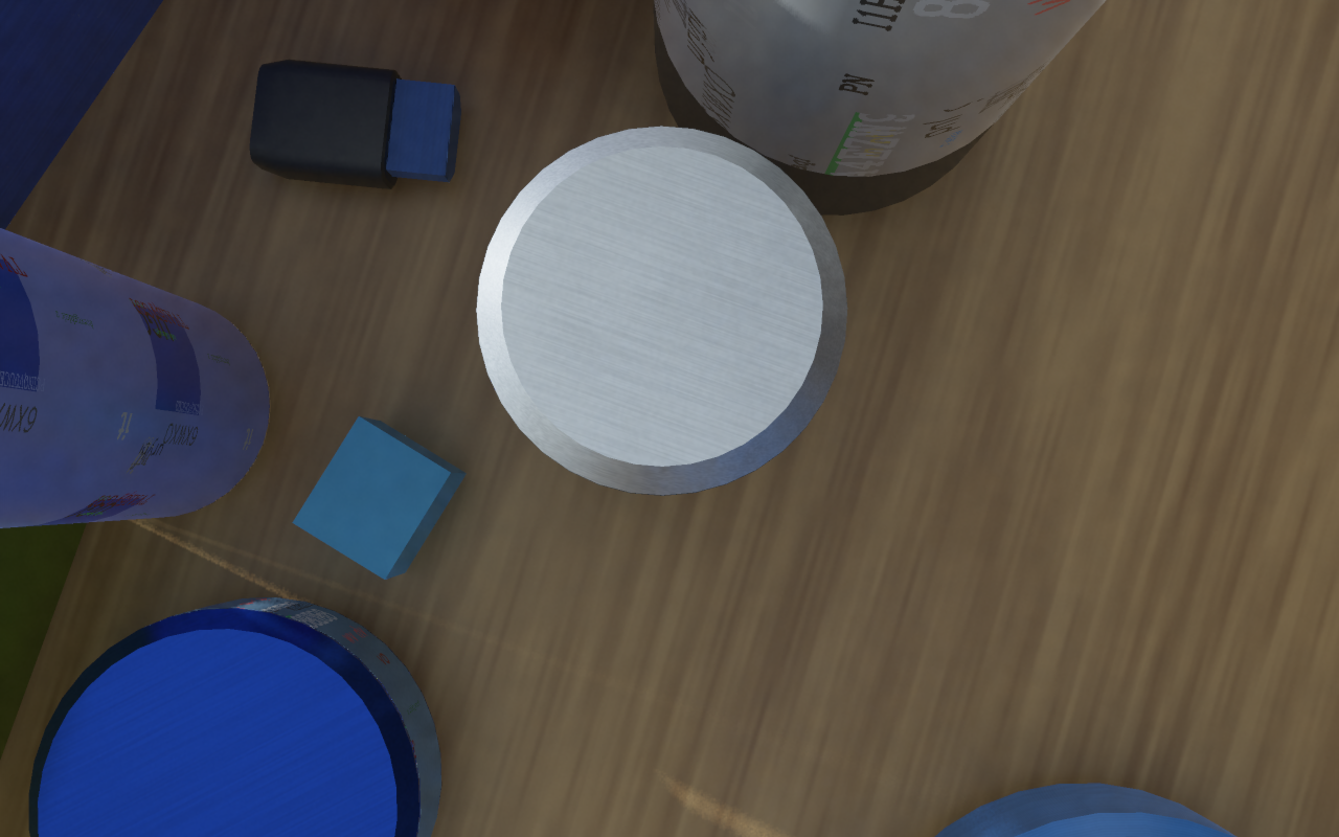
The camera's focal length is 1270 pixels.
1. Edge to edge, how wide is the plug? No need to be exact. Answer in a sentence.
I'd put it at 3 cm.
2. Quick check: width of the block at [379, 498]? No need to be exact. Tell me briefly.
Around 3 cm across.
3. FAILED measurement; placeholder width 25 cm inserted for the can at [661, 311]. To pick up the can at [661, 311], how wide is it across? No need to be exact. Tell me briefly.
About 5 cm across.
